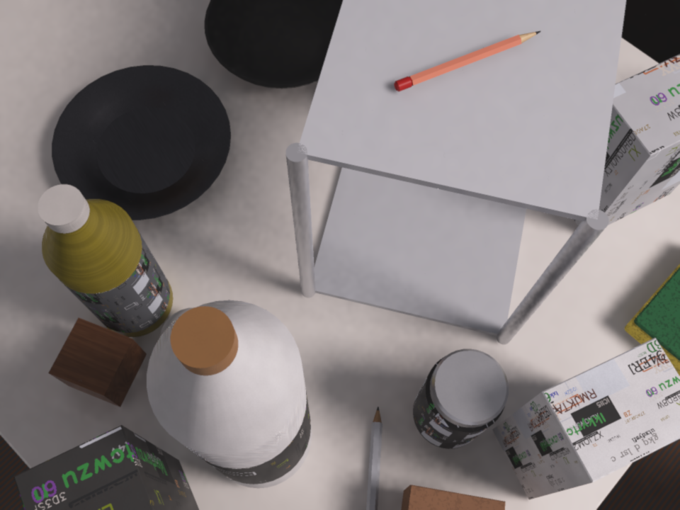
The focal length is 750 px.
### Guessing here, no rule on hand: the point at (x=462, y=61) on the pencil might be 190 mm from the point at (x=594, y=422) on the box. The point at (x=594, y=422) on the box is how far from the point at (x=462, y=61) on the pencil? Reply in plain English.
From the point at (x=462, y=61) on the pencil to the point at (x=594, y=422) on the box it is 246 mm.

